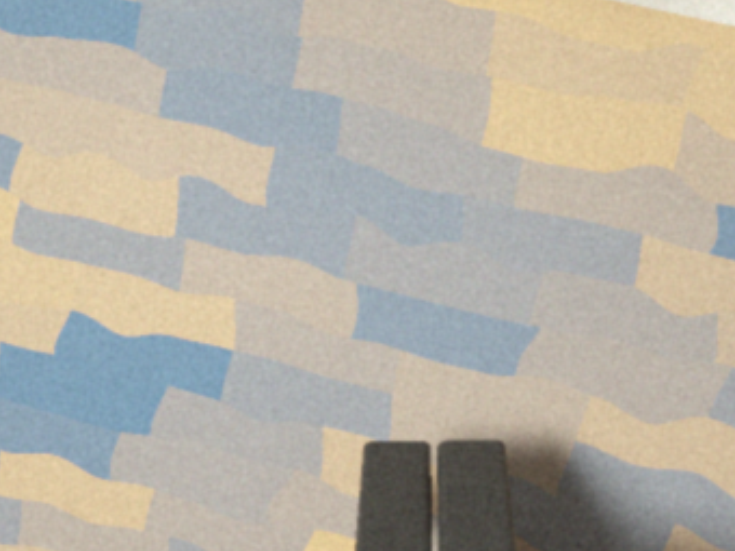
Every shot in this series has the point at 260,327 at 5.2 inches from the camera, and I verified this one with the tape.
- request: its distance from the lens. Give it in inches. 5.2
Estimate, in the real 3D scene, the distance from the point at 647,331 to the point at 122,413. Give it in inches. 3.2
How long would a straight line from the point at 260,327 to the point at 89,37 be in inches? 1.9
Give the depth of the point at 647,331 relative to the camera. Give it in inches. 4.7
